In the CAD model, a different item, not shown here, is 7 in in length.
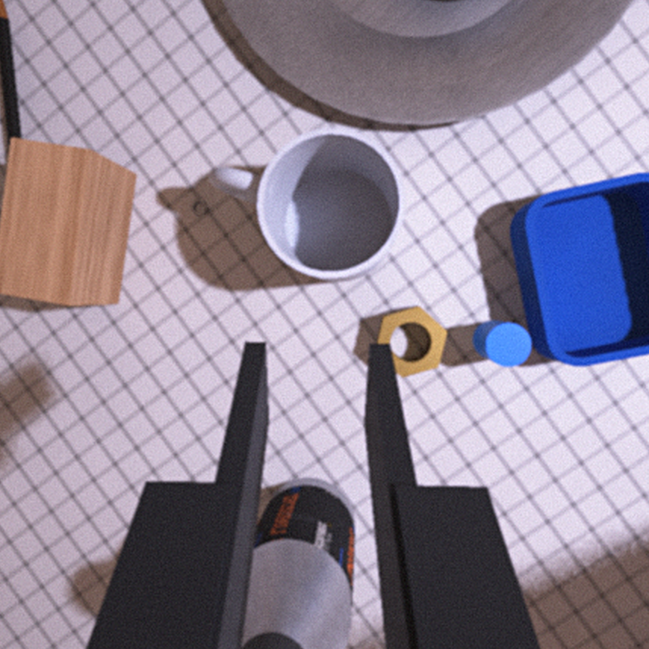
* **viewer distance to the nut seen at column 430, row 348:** 14 in
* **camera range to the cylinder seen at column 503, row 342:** 13 in
